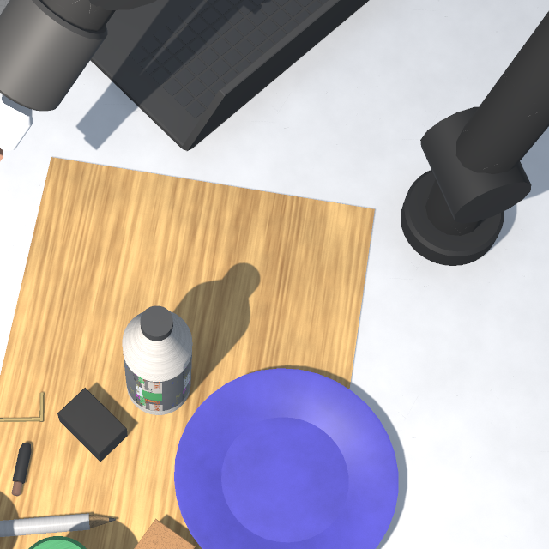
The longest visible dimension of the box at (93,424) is 0.07 metres.
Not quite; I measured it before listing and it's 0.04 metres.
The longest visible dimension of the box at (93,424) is 0.04 metres.
